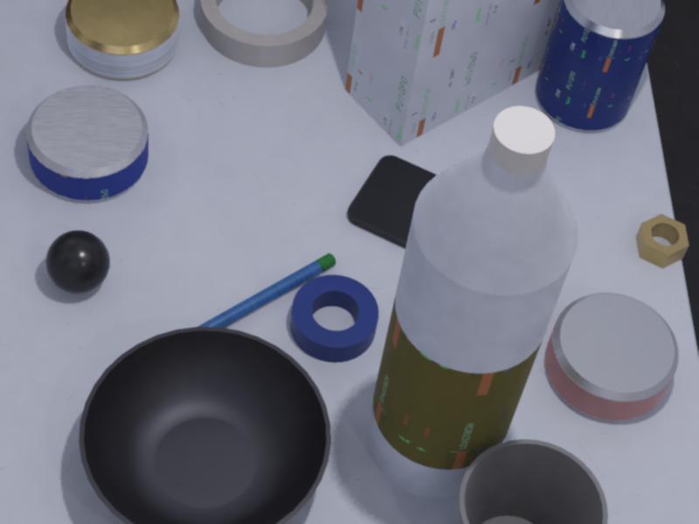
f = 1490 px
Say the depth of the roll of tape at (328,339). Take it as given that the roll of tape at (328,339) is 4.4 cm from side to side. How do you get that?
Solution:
Real span ≈ 4.4 cm, as given
Edge pixels: (291, 313), (377, 324)
Apparent span = √((377 - 291)² + (324 - 313)²) = 87 px
Depth = focal length × real span / apparent span = 1490 × 4.4 / 87 = 75.4 cm
